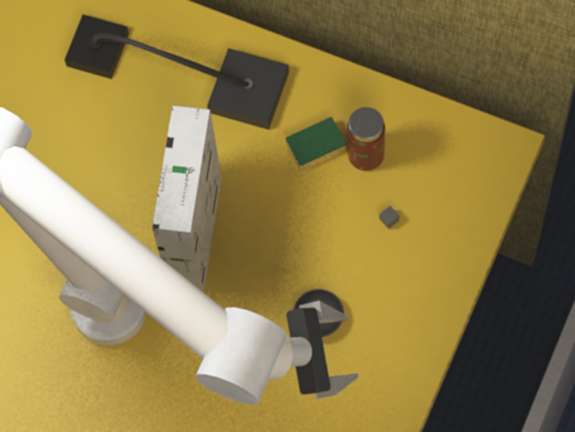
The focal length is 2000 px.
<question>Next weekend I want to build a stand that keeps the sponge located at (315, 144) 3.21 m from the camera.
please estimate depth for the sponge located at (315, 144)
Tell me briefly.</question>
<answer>Close to 3.33 m.</answer>
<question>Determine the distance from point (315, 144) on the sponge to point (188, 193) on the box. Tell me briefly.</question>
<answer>I'd say 0.36 m.</answer>
